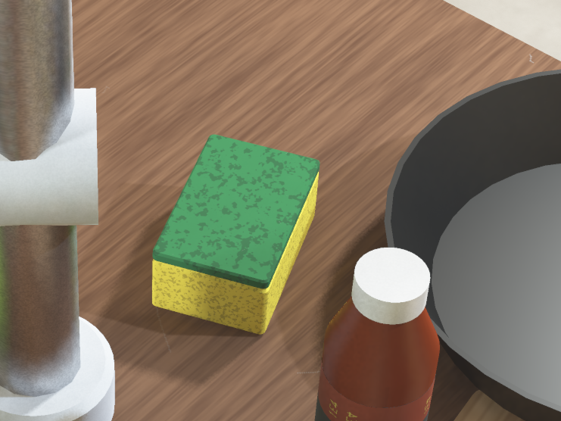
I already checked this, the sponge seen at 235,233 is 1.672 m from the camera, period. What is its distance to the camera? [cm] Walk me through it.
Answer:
Depth = 167.2 cm (as stated)
No estimate is needed, so the answer is 167.2 cm.
